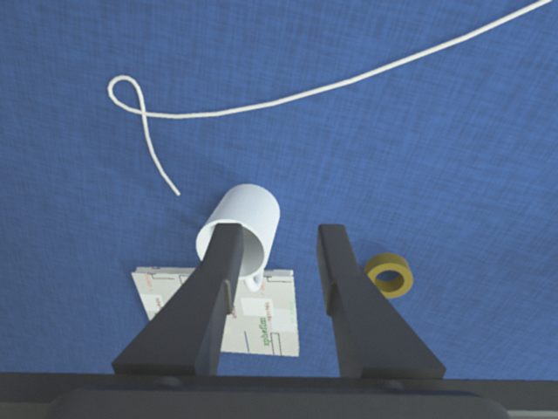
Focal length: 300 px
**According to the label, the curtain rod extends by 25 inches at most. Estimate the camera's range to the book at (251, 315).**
The camera is 15.7 inches from the book at (251, 315).

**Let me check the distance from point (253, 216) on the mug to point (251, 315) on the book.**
That's roughly 7.3 inches.

